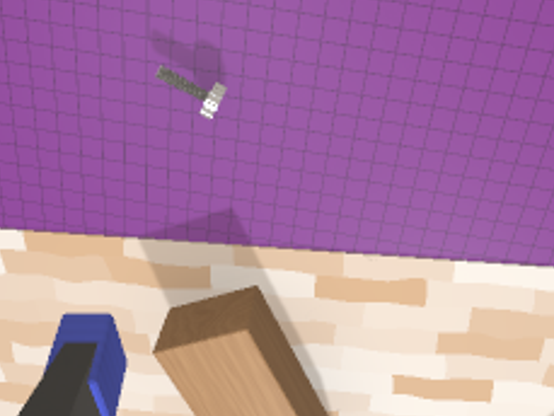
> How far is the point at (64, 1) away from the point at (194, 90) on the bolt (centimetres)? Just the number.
5
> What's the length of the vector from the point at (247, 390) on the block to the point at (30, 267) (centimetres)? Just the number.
10.2
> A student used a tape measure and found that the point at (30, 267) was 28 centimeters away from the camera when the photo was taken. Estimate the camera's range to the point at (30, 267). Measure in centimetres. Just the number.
28
